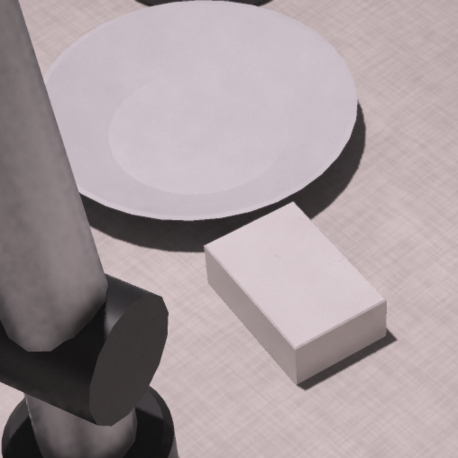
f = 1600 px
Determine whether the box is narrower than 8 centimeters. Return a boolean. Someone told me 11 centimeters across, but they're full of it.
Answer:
True
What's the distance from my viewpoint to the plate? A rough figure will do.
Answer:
86 centimeters
